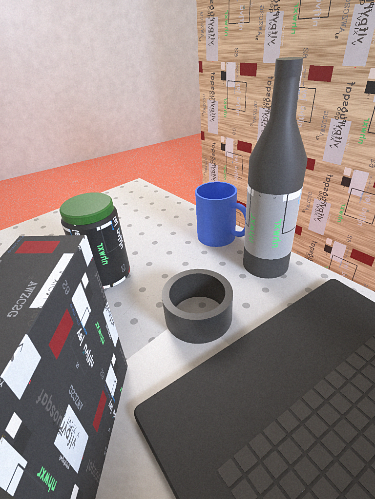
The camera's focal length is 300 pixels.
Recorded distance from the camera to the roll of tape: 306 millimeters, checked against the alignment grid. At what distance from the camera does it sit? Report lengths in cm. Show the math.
Depth = 30.6 cm, as given
Answer: 30.6 cm
